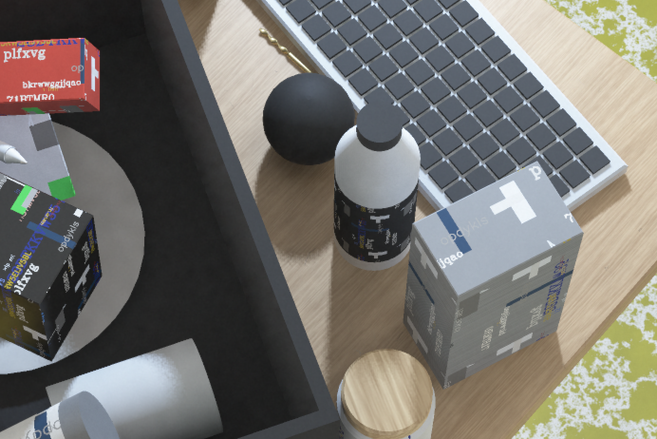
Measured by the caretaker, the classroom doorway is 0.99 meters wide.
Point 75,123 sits 1.59 meters from the camera.
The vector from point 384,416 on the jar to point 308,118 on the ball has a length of 0.25 meters.
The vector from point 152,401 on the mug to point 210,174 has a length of 0.18 meters.
